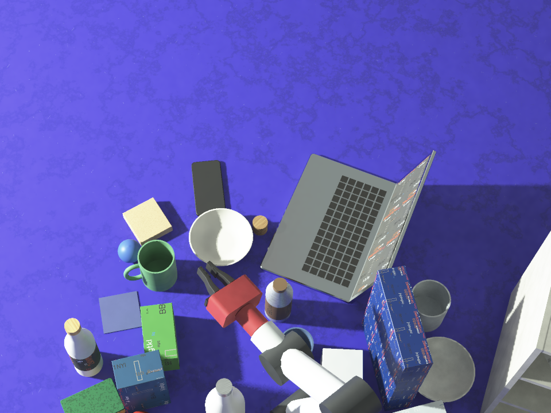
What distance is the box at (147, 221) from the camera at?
about 222 cm
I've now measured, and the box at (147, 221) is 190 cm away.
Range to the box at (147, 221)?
190 cm
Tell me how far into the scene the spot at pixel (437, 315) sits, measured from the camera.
about 177 cm
